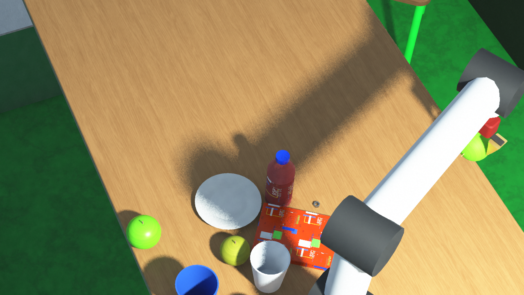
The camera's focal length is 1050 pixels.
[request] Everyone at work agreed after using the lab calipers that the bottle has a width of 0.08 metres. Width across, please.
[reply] Using the given value, 0.08 metres.
